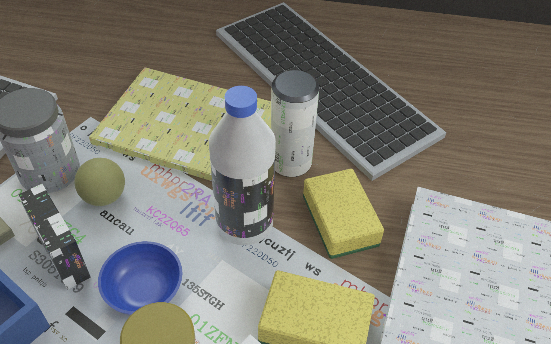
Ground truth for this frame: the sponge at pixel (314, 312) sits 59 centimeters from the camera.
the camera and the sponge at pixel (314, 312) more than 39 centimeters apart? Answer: yep
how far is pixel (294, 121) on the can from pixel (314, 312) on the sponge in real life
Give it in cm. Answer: approximately 21 centimeters
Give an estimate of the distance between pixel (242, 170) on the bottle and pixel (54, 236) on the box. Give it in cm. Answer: approximately 20 centimeters
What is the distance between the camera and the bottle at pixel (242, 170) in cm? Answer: approximately 58 centimeters
